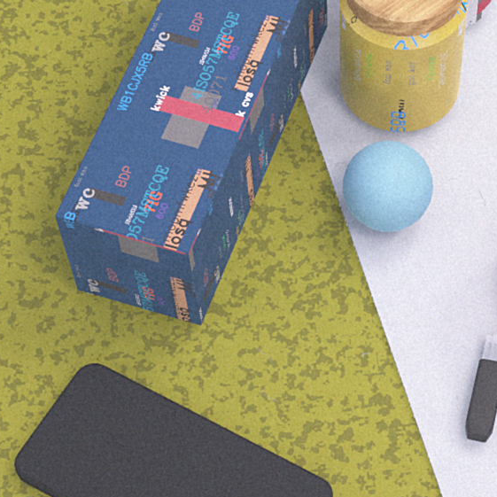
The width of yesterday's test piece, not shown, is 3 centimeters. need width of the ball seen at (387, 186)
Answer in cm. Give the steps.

Depth ≈ 80.1 cm
Endpoints: (355, 154), (419, 218)
Size in pixels = √((419 - 355)² + (218 - 154)²) = 91 px
Focal length ≈ 1600 px
Actual size = depth × size in pixels / focal length = 80.1 × 91 / 1600 = 4.6 cm
